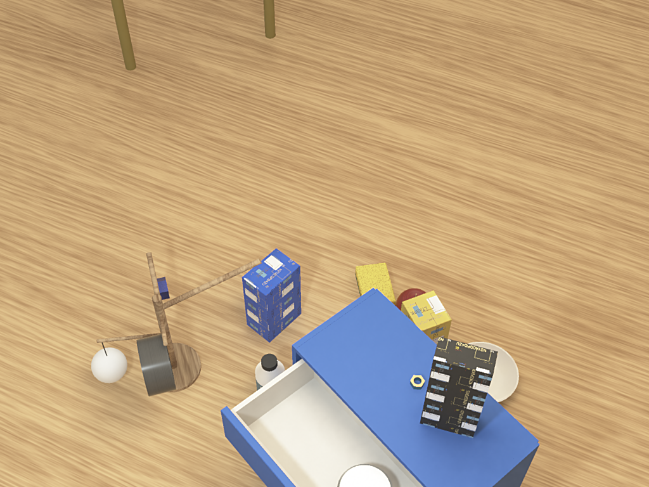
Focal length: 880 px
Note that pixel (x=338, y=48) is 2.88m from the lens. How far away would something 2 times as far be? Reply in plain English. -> It works out to 5.76m.
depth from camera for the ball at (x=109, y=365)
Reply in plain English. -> The depth is 2.01m.
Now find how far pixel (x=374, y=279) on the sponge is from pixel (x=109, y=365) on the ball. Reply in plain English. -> Straight line: 0.7m.
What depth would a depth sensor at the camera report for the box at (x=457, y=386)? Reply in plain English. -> That's 1.48m.
